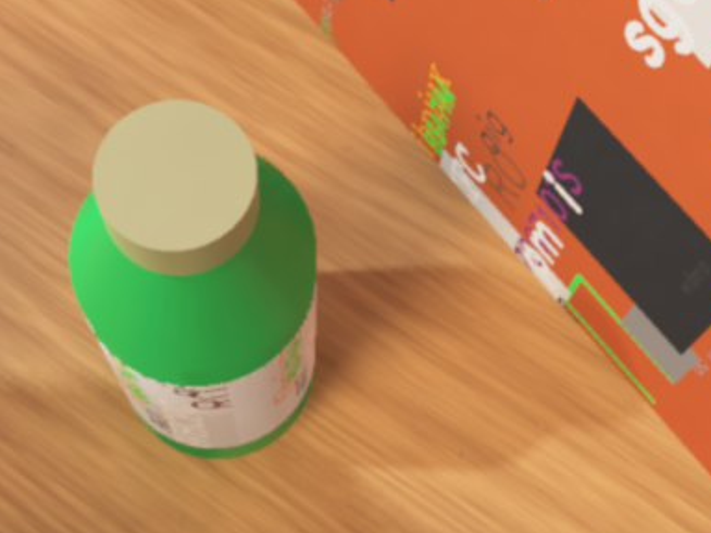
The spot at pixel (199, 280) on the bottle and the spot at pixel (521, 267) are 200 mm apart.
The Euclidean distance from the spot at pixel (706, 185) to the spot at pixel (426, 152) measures 178 mm.
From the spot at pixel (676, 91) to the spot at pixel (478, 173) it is 152 mm.
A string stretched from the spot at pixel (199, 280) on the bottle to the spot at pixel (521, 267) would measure 200 mm.
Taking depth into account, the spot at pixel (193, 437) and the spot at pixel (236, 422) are 25 mm apart.
